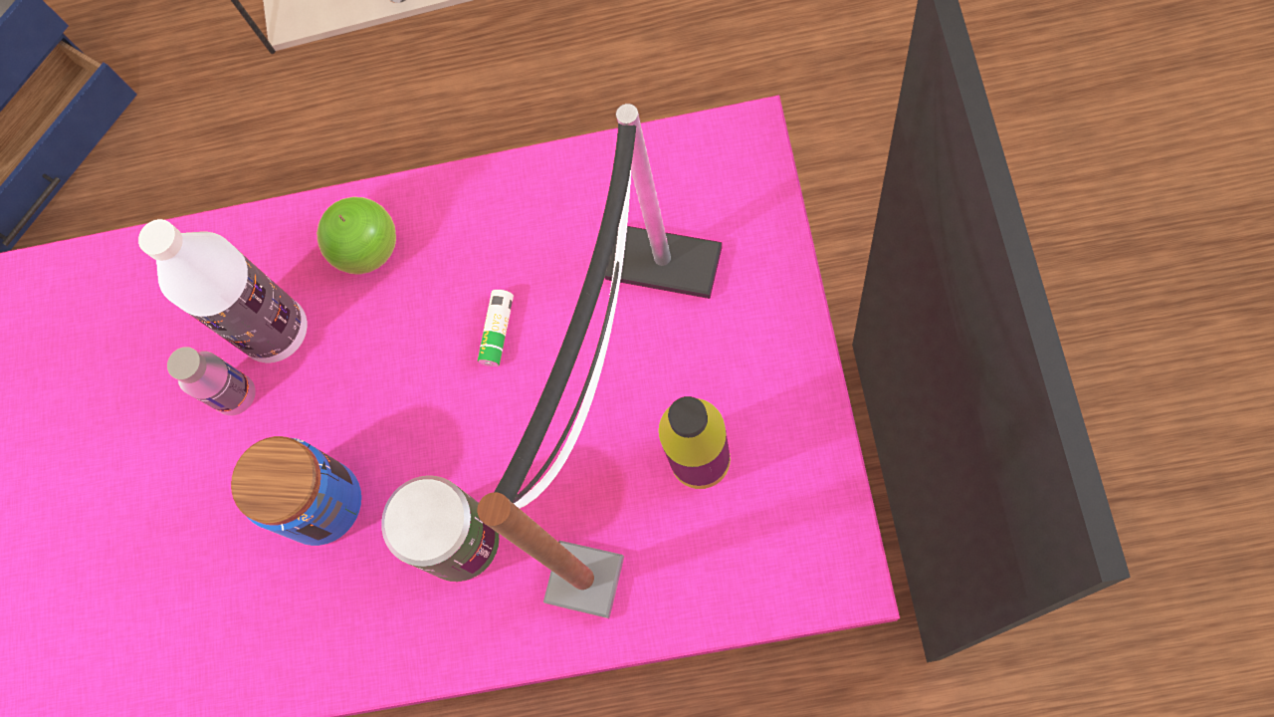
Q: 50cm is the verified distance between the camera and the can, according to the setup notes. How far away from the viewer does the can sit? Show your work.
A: Distance ≈ 50.0 cm, as given
No estimate is needed, so the answer is 50.0 cm.
